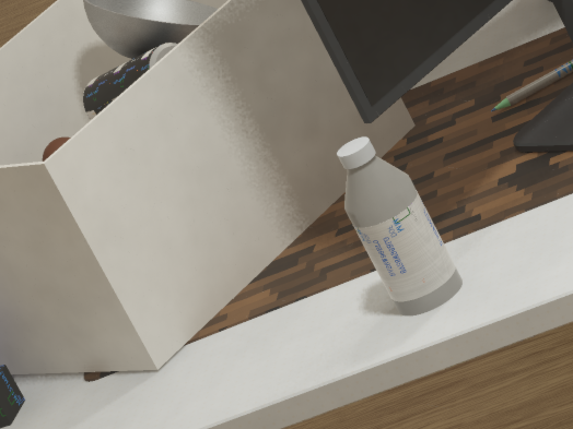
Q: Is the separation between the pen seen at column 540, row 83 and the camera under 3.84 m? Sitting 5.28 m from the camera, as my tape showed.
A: No
